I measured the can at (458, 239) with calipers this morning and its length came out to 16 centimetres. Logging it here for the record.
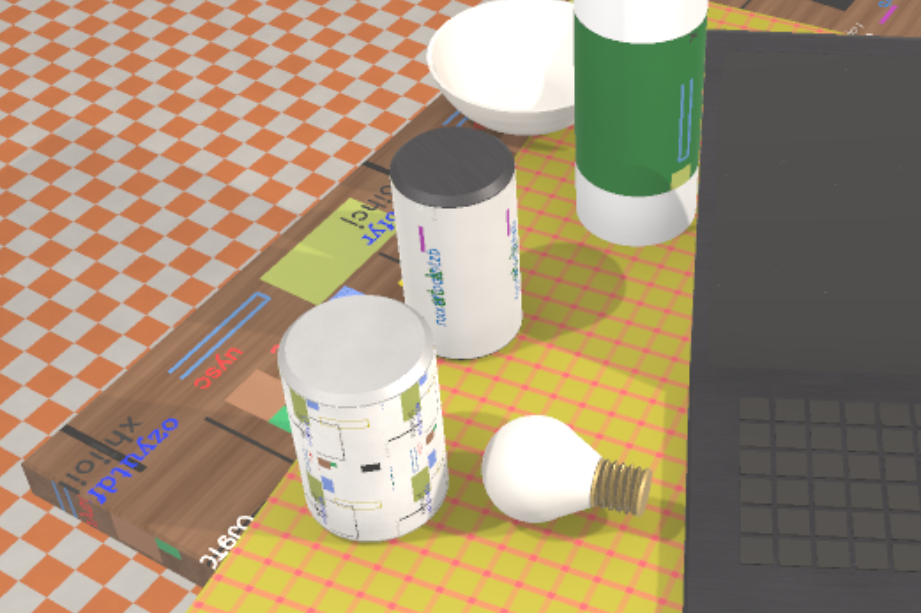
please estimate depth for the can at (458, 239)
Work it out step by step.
Actual size = 16.0 cm, as given
Edges: (447, 128), (473, 357)
Size in the image = √((473 - 447)² + (357 - 128)²) = 230 px
Focal length ≈ 1550 px
Distance from the camera = focal length · actual size / size in the image = 1550 · 16.0 / 230 = 107.8 cm
